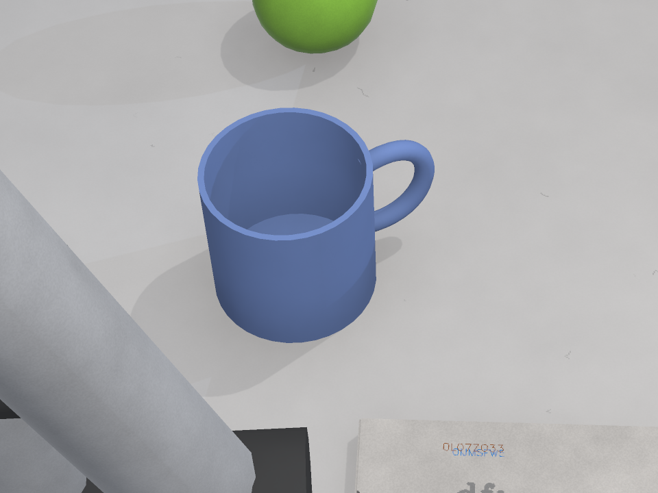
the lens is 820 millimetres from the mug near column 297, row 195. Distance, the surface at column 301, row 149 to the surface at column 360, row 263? 70 millimetres.
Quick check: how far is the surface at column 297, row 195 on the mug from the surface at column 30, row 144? 163 millimetres.
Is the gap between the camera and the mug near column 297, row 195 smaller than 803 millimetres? No.
